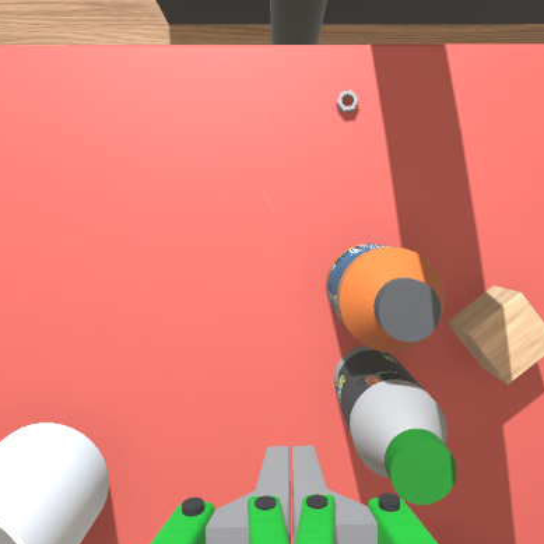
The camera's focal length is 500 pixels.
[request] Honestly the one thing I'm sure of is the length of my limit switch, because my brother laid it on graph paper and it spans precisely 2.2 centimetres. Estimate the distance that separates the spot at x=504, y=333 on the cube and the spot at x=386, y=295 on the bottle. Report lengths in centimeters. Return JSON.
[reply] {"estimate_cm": 12.8}
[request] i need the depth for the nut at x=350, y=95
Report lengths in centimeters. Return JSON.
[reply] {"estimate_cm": 34.5}
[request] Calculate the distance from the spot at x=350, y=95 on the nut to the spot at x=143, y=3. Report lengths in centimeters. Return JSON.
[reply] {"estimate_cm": 99.7}
